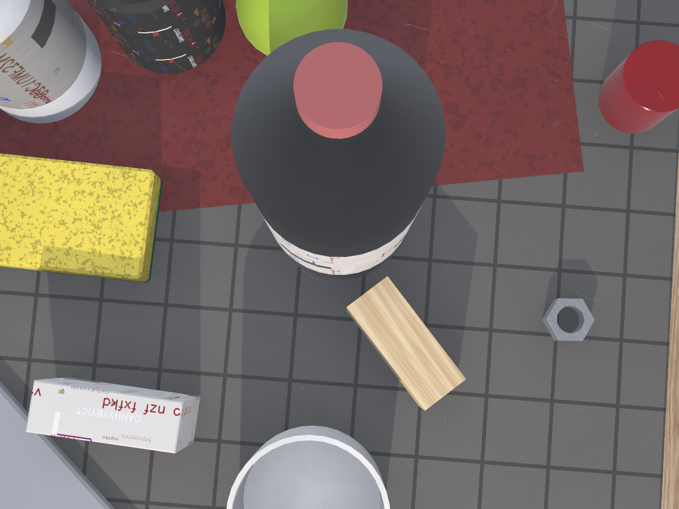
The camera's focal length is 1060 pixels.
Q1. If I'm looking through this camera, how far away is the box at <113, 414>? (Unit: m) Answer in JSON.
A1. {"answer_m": 0.585}

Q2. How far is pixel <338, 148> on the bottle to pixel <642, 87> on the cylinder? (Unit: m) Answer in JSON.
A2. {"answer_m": 0.295}

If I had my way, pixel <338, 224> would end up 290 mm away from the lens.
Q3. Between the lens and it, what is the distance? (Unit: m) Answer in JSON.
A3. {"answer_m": 0.424}

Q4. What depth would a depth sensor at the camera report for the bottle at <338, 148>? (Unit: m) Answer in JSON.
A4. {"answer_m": 0.383}

